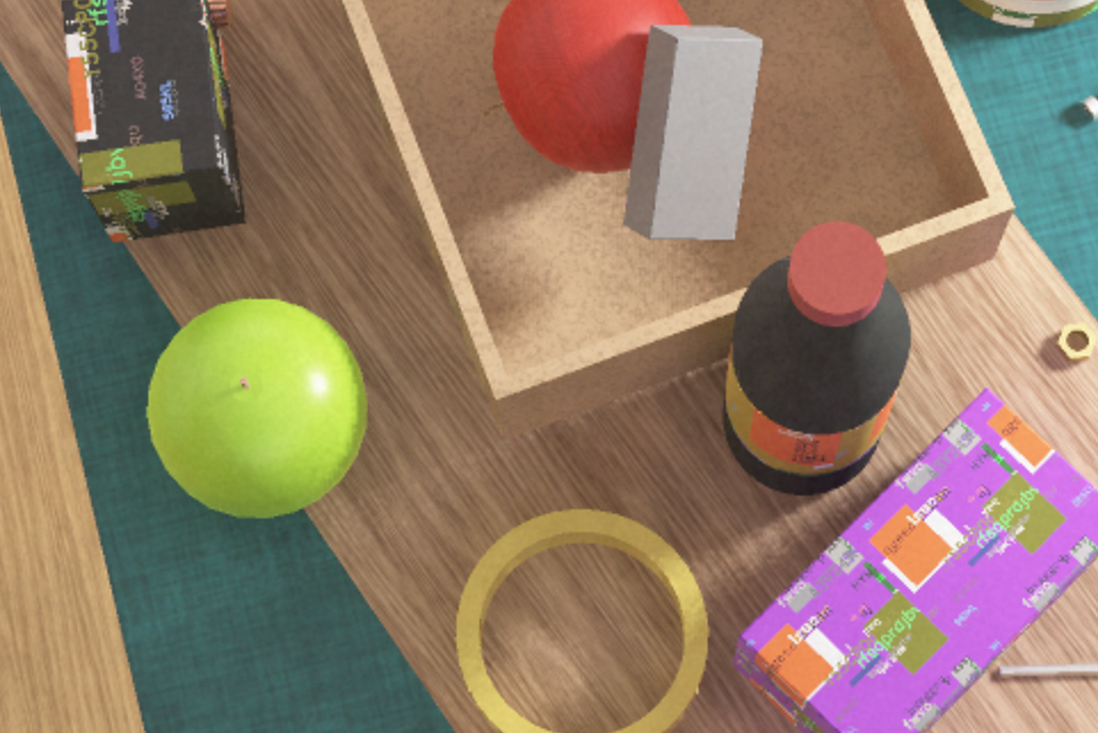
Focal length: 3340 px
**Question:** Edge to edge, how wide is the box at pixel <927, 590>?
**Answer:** It's about 69 millimetres across.

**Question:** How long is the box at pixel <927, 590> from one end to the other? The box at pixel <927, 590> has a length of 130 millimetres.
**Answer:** 130 millimetres, going by the figure you gave.

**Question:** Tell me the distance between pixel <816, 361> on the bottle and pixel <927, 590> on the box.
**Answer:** It comes to 120 millimetres.

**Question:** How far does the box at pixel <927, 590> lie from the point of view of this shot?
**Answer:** 1154 millimetres from the camera.

